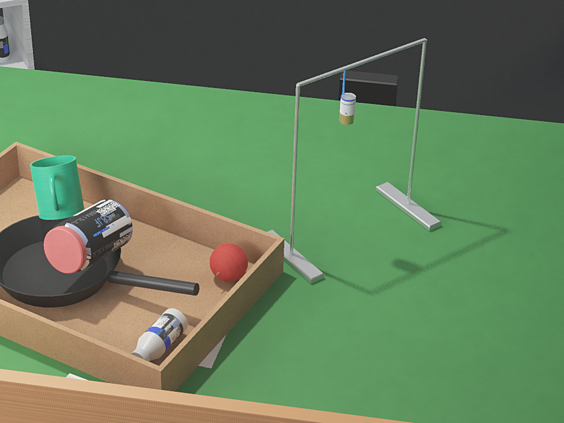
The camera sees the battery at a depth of 2.31 meters.
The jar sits 2.27 meters from the camera.
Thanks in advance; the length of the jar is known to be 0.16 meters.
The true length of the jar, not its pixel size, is 0.16 meters.
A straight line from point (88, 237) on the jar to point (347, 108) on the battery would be 0.48 meters long.
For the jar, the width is 0.08 meters.
